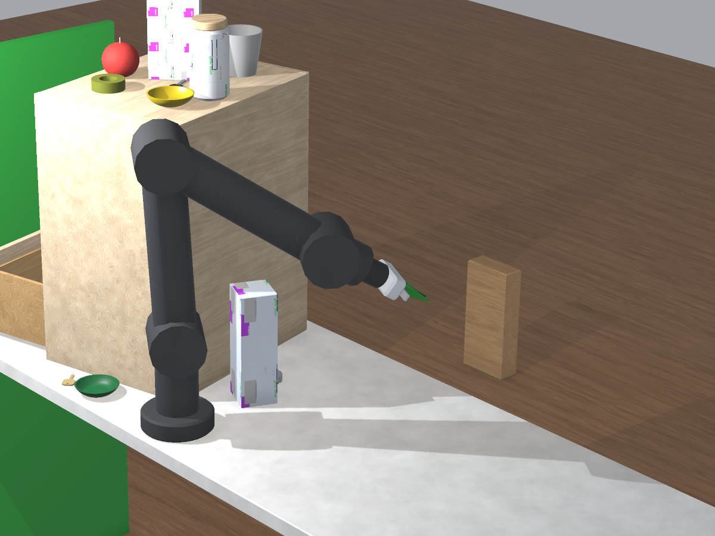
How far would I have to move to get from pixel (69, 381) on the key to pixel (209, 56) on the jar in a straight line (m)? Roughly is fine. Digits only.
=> 0.6
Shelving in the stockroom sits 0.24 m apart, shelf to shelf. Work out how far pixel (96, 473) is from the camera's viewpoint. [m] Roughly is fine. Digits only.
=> 4.4
